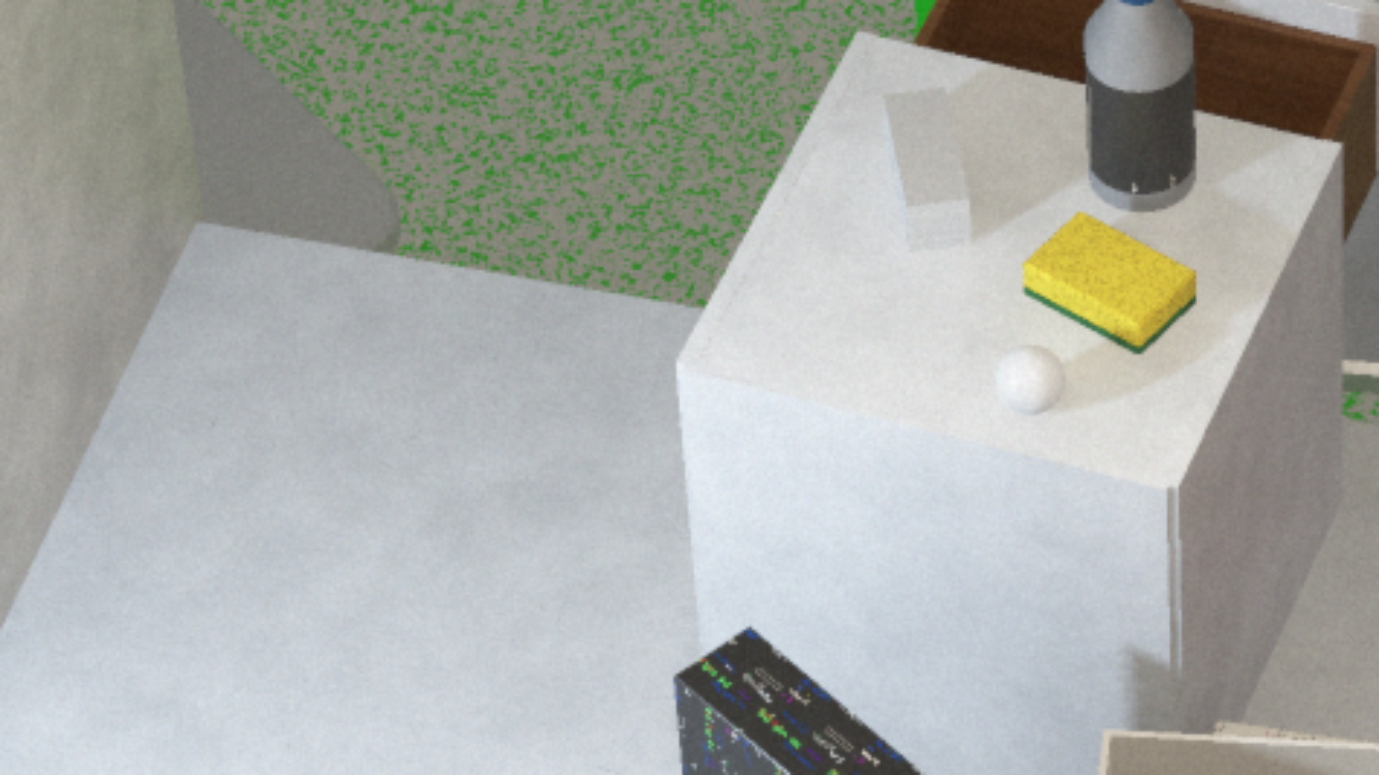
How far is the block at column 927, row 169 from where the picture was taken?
approximately 443 cm

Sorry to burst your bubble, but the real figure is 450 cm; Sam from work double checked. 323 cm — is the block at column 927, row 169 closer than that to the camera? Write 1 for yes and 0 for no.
0

